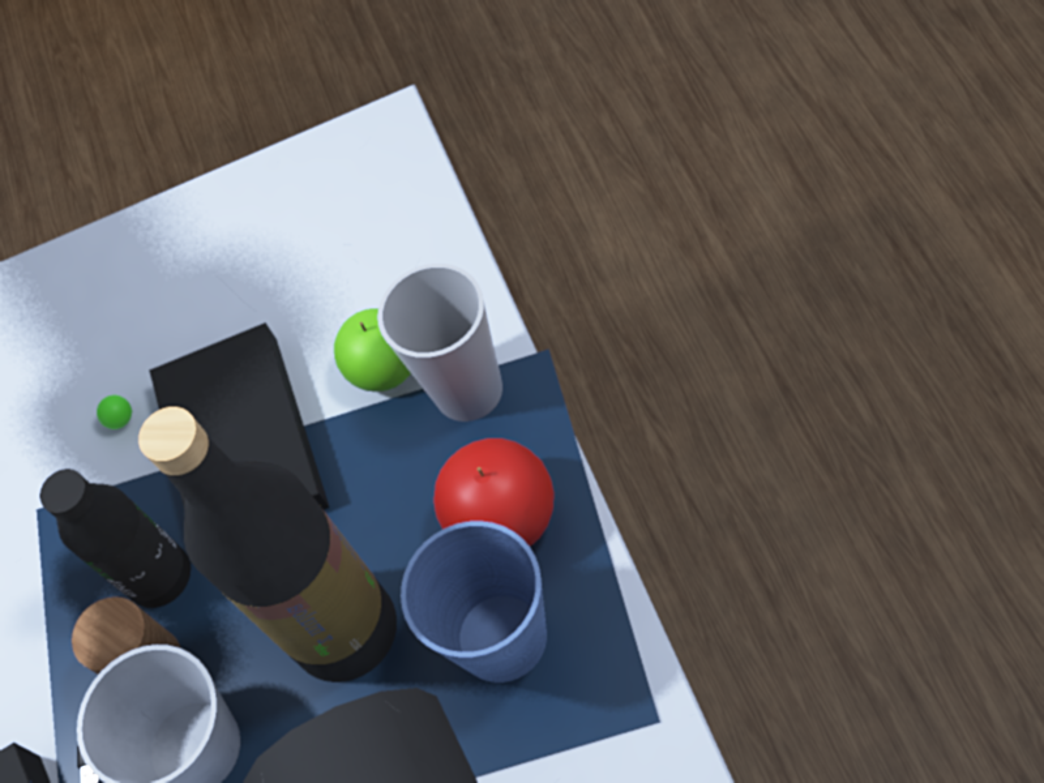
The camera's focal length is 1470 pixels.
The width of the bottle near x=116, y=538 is 4.7 centimeters.
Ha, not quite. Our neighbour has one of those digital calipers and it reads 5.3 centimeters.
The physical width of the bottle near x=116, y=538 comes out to 5.3 centimeters.
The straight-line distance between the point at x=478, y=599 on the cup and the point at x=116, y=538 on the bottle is 26.9 centimeters.
